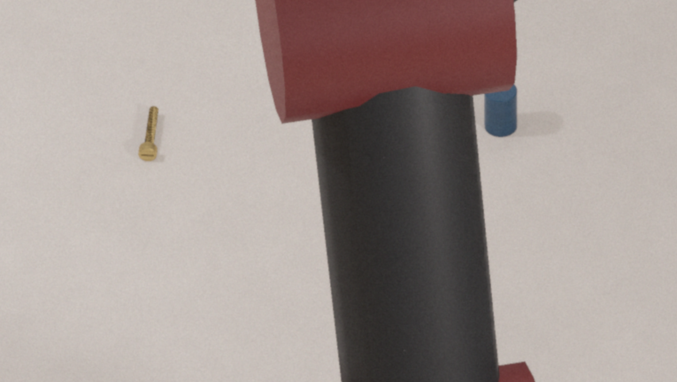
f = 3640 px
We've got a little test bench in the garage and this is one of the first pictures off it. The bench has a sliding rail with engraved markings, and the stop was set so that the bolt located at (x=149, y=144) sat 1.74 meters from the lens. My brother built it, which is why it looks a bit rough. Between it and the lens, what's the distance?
1.74 meters

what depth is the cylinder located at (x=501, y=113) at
1.74 meters

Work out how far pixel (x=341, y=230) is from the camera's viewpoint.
1.35 meters

